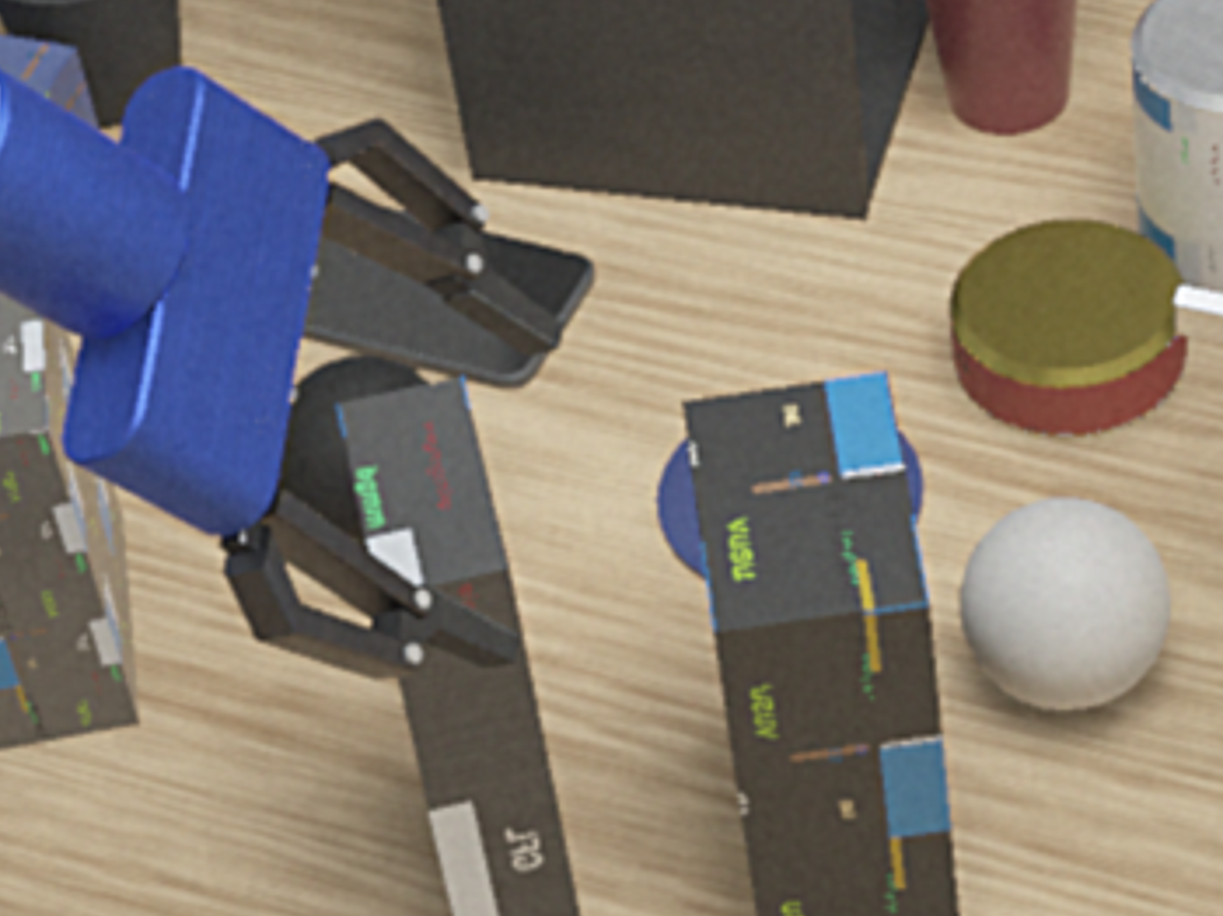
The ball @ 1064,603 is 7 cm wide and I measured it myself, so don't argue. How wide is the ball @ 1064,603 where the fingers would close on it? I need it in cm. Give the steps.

Real size = 7.0 cm (from the question)
No estimate is needed, so the answer is 7.0 cm.
